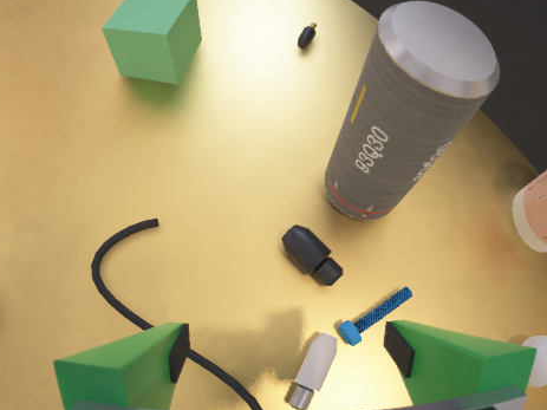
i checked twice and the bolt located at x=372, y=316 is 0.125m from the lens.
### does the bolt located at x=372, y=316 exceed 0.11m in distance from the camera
Yes.

